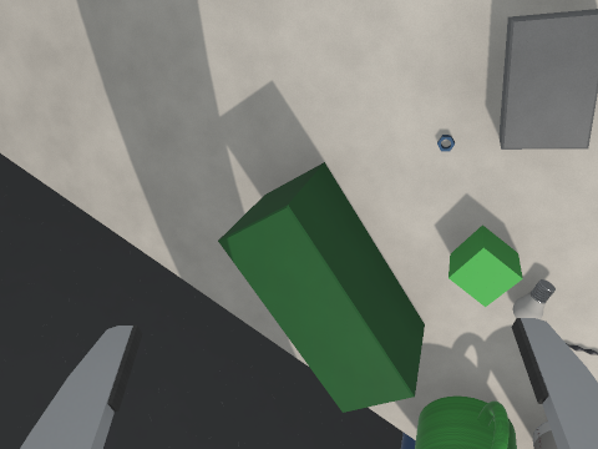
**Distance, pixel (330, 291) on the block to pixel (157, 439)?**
Around 0.498 m.

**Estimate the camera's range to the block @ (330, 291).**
About 0.273 m from the camera.

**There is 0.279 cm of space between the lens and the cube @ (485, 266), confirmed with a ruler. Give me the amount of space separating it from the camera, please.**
About 0.279 m, going by the photo. Is 0.279 cm a typo?

